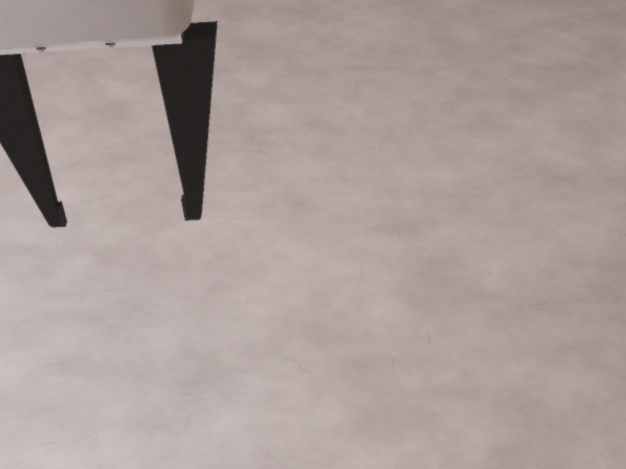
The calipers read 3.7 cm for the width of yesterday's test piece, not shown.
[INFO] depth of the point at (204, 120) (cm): 78
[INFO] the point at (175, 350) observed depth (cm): 108
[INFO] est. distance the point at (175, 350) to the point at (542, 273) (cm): 29
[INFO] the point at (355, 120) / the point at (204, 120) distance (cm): 63
